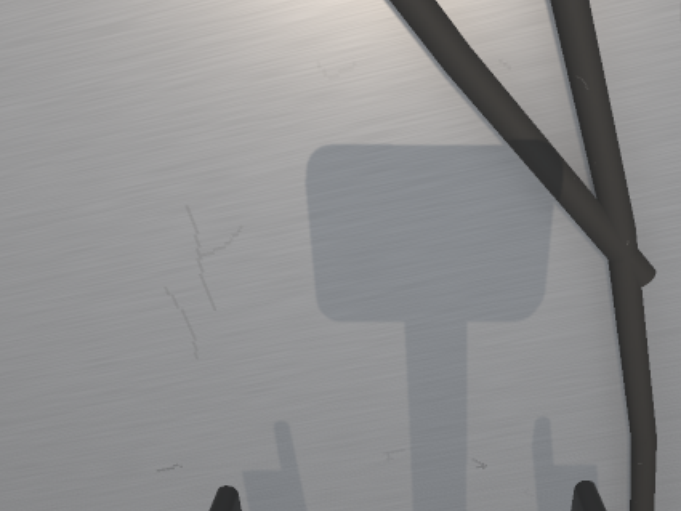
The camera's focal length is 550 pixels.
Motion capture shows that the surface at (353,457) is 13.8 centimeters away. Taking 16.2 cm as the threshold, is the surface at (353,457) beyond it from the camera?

no

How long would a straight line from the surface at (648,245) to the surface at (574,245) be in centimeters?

1.6 cm

